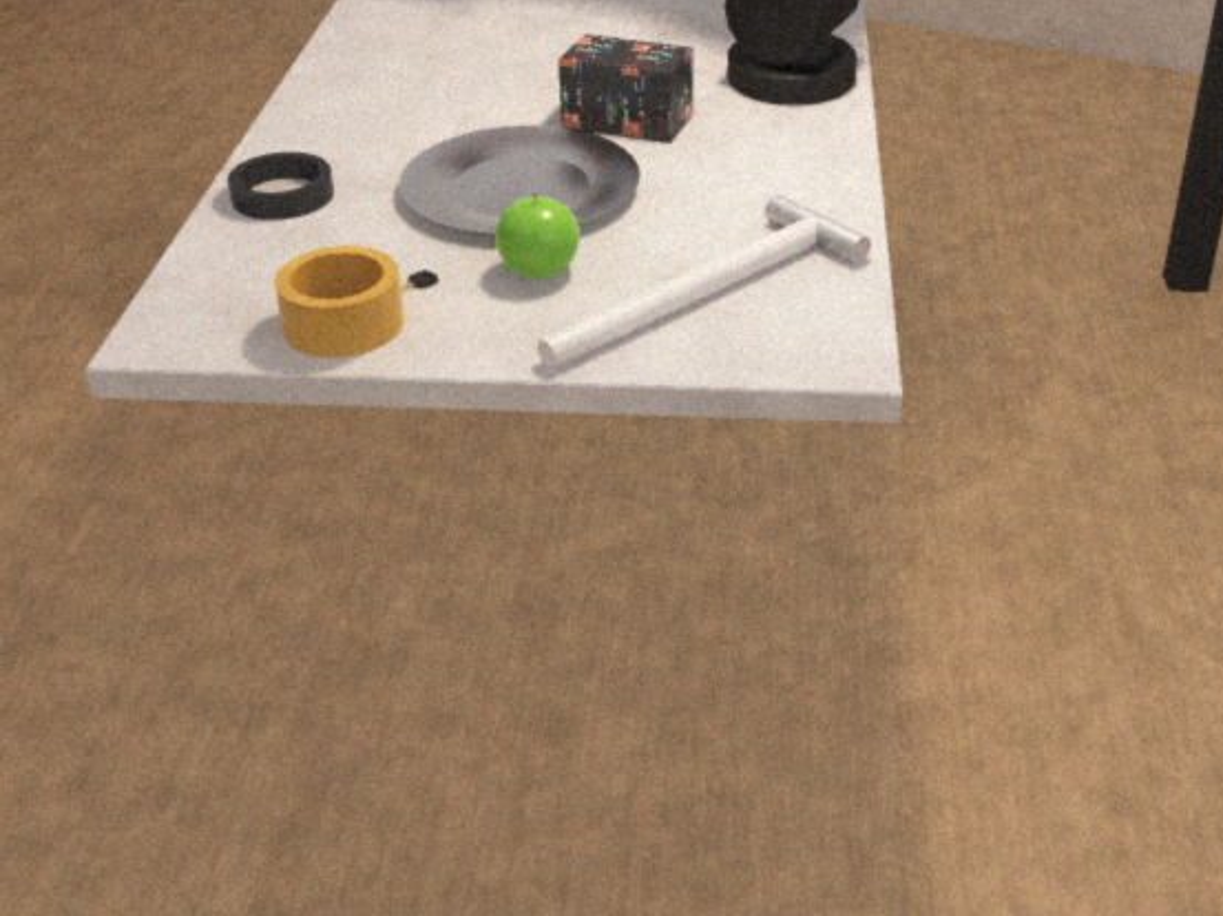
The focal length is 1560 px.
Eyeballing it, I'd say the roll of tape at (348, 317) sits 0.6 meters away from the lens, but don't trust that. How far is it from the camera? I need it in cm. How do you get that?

True span ≈ 9.7 cm
Endpoints: (279, 311), (399, 291)
Span in the image = √((399 - 279)² + (311 - 291)²) = 122 px
Distance = focal length × true span / span in the image = 1560 × 9.7 / 122 = 124.0 cm
